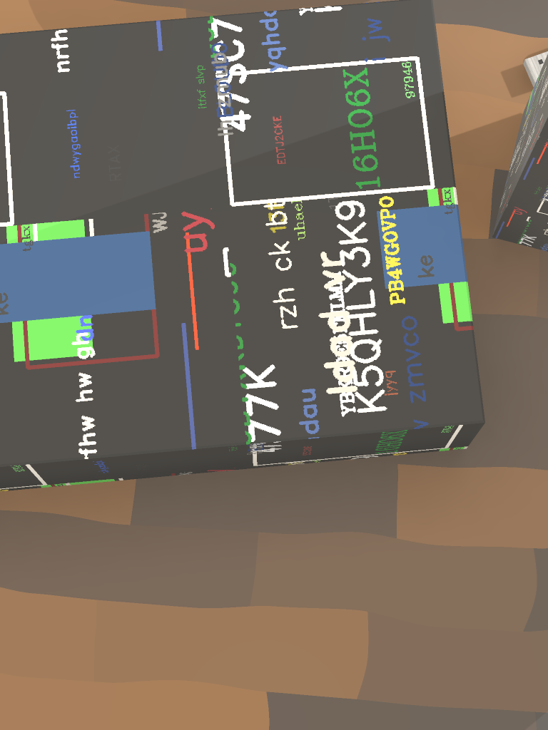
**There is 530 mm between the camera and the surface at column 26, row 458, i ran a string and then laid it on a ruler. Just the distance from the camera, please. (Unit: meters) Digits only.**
0.53

